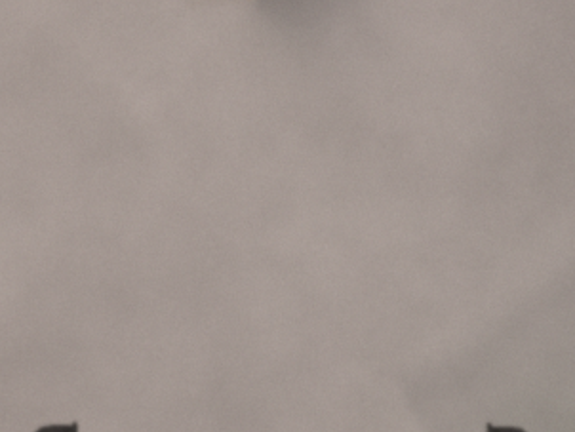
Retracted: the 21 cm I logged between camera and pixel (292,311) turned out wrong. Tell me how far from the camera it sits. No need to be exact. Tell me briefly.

Roughly 25 cm from the viewpoint.

